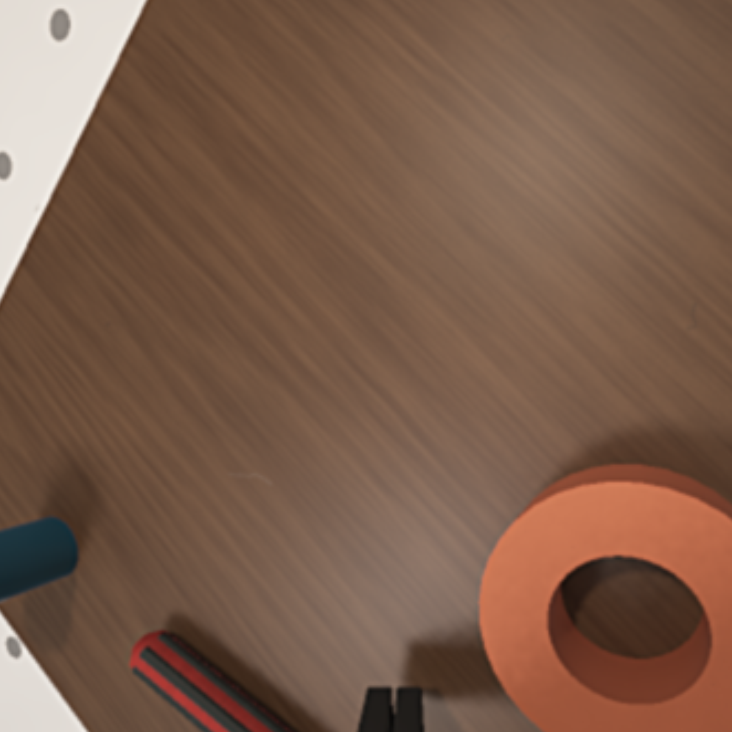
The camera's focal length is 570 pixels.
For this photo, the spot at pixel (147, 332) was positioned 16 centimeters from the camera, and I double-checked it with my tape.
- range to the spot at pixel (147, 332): 16 centimeters
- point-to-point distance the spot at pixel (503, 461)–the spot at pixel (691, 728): 6 centimeters
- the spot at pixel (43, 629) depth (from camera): 19 centimeters
